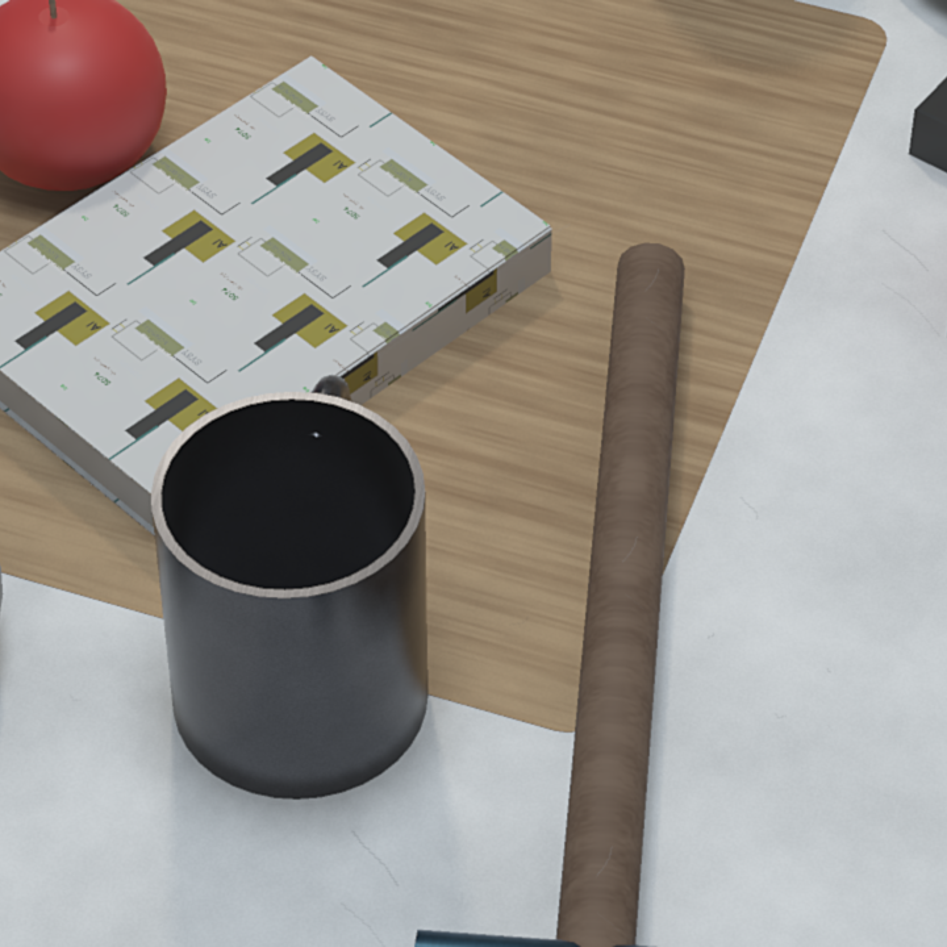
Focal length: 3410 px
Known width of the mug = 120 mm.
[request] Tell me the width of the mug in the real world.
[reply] 120 mm
